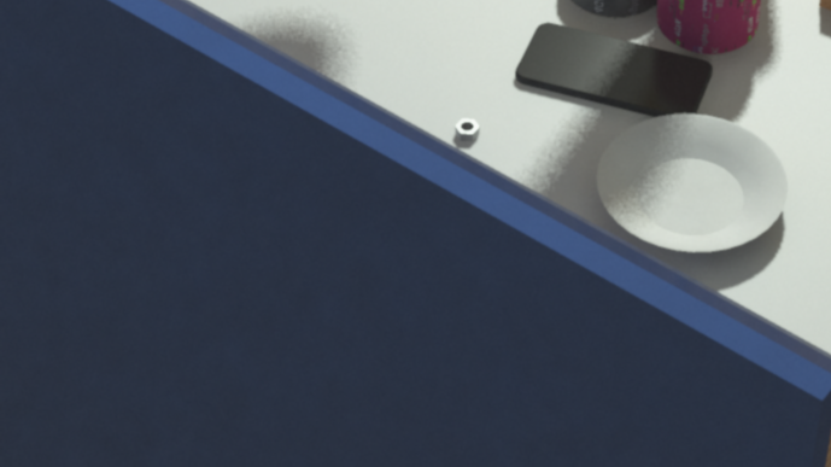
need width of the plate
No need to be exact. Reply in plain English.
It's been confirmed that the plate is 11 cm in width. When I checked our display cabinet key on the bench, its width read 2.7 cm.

That's given as 11 cm.

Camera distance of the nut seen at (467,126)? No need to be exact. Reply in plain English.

The depth is 139 cm.

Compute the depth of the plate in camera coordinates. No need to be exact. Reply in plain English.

The depth is 137 cm.

